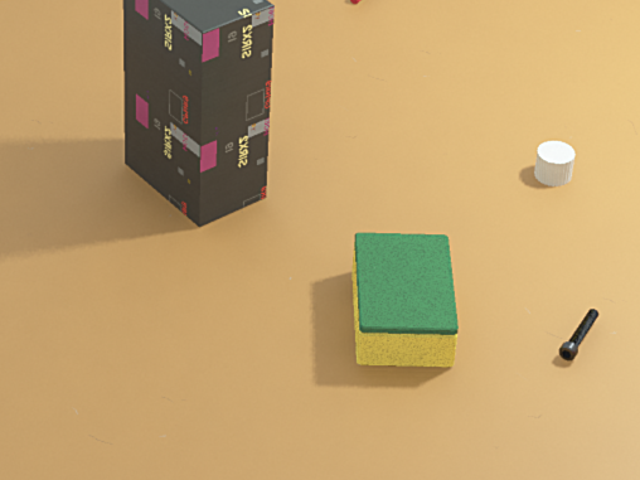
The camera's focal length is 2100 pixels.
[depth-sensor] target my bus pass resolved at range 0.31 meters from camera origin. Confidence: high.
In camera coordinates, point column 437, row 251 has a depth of 1.46 meters.
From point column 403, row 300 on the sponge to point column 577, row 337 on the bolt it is 0.12 meters.
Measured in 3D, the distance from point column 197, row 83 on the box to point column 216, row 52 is 0.03 meters.
